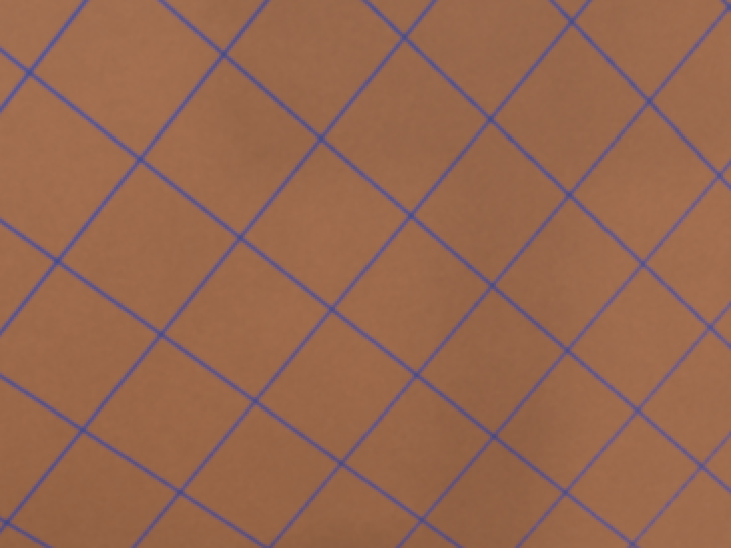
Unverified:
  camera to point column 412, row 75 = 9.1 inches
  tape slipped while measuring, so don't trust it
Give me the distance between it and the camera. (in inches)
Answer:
About 4.3 inches
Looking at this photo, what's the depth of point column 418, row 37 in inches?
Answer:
About 4.2 inches
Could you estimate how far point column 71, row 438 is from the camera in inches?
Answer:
About 4.3 inches
